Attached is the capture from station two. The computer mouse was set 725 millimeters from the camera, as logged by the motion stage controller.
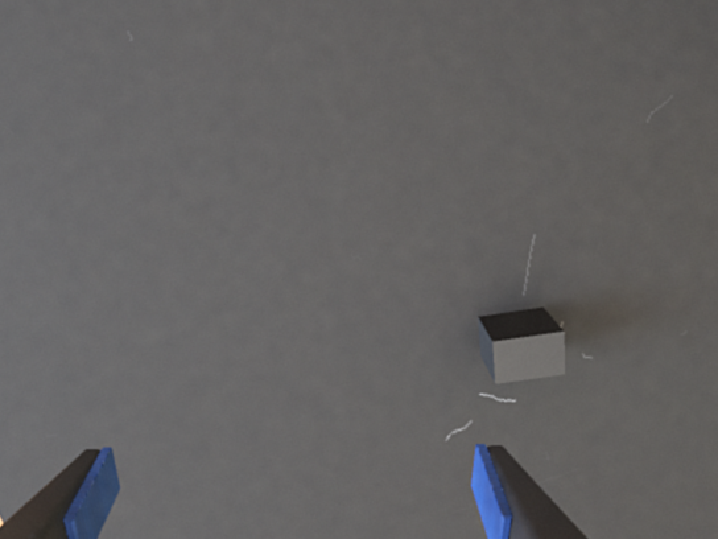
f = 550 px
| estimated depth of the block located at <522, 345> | 221 millimeters |
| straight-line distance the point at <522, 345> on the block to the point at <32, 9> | 218 millimeters |
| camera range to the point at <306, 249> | 225 millimeters |
